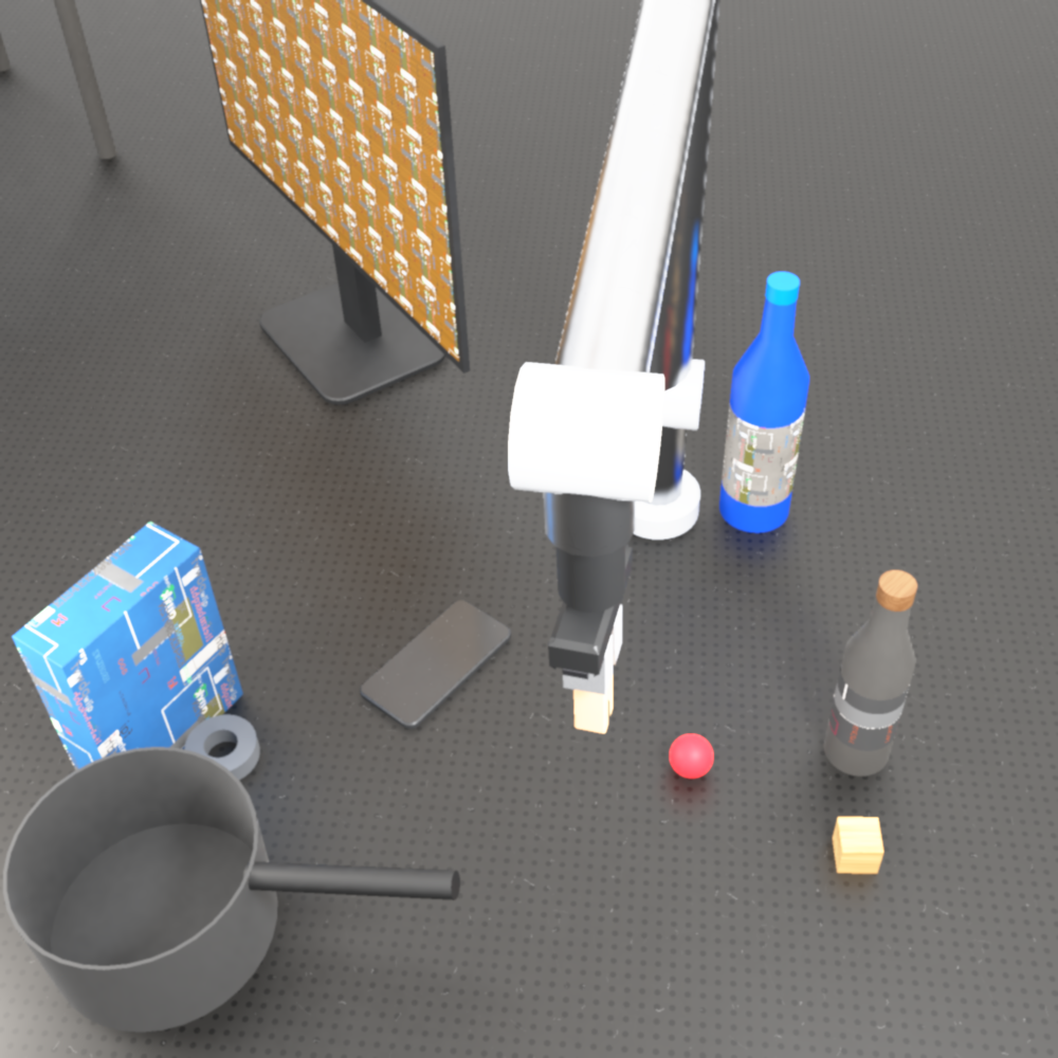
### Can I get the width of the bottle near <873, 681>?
~58 millimetres

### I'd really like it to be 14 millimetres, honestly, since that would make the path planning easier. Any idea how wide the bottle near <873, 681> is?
~58 millimetres

